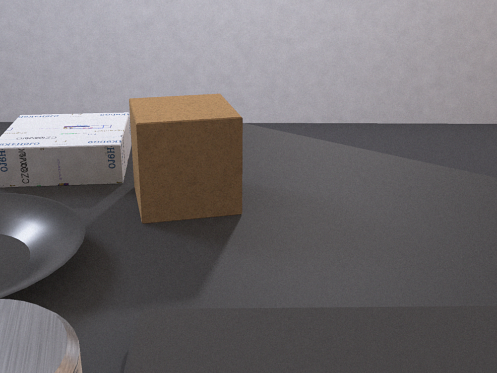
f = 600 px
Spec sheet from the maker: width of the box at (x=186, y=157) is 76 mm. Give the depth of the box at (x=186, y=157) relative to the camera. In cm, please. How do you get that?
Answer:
True span = 7.6 cm (from the question)
Opposite edges: (133, 161), (242, 154)
Span in the image = sqrt((242 - 133)^2 + (161 - 154)^2) = 109 px
Depth = focal length * true span / span in the image = 600 * 7.6 / 109 = 41.8 cm
